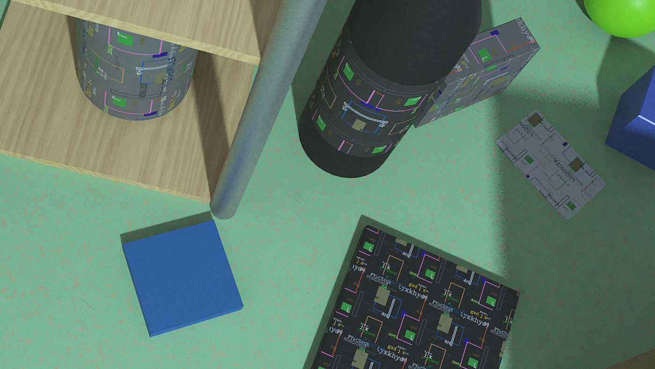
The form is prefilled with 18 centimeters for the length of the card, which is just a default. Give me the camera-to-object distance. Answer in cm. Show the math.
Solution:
Physical span ≈ 8.6 cm
Opposite edges: (515, 125), (586, 202)
Span in the image = √((586 - 515)² + (202 - 125)²) = 105 px
Focal length ≈ 950 px
Distance = focal length · physical span / span in the image = 950 · 8.6 / 105 = 77.8 cm
